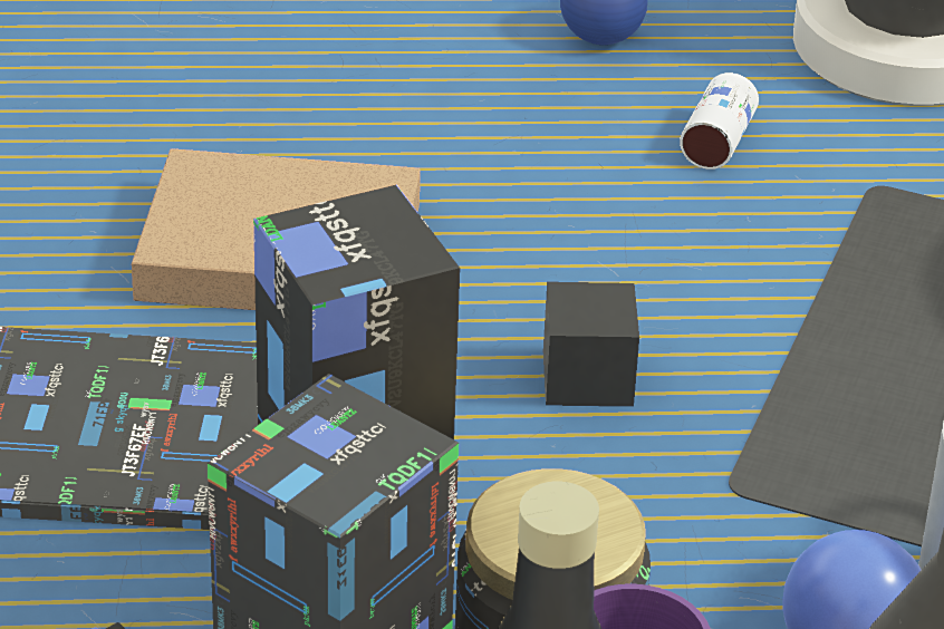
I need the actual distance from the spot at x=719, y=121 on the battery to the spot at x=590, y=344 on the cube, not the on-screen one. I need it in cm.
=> 25
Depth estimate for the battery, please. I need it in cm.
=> 158
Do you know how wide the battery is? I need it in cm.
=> 3
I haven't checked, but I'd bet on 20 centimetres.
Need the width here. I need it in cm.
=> 3
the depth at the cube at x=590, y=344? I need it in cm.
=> 138
